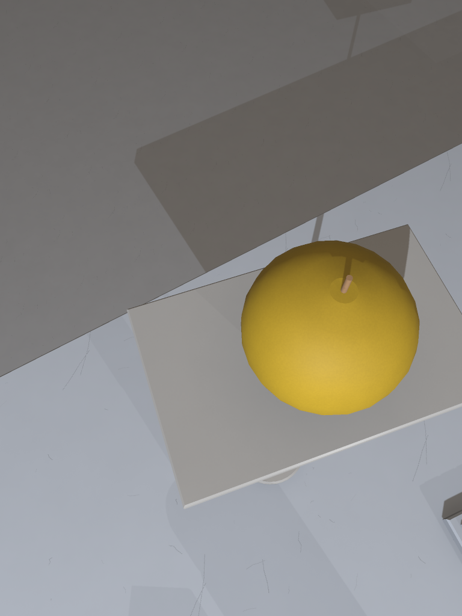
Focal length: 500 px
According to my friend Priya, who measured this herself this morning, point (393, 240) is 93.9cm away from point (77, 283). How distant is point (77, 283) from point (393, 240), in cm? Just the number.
93.9
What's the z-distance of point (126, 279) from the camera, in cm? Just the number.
107.2
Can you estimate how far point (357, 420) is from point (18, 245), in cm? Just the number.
107.5
